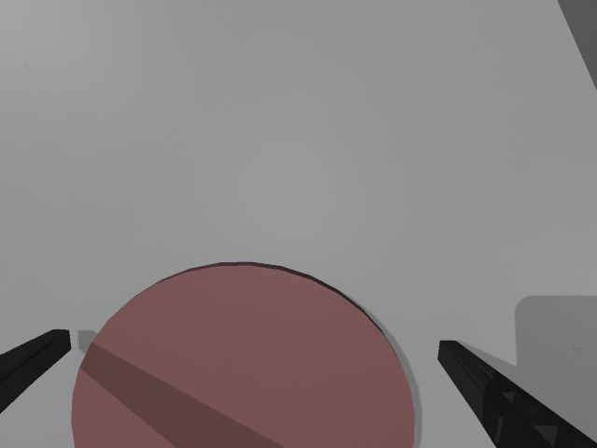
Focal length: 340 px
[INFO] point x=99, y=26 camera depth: 9 cm.
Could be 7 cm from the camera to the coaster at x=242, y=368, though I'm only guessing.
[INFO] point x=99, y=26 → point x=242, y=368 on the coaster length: 10 cm.
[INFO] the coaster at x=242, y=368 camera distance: 10 cm.
